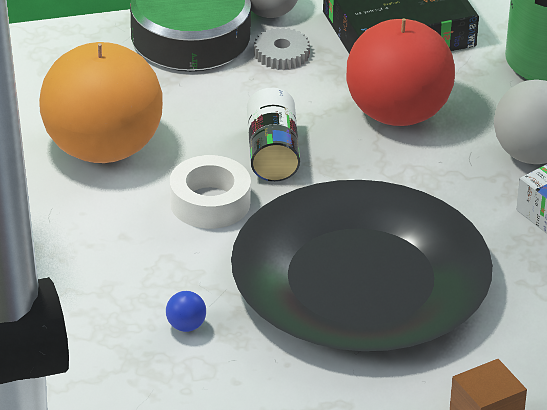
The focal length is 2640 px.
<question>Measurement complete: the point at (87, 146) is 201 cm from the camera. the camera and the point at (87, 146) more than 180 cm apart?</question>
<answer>yes</answer>
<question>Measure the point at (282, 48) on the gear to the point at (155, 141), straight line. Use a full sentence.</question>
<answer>The straight-line distance between the point at (282, 48) on the gear and the point at (155, 141) is 15 cm.</answer>
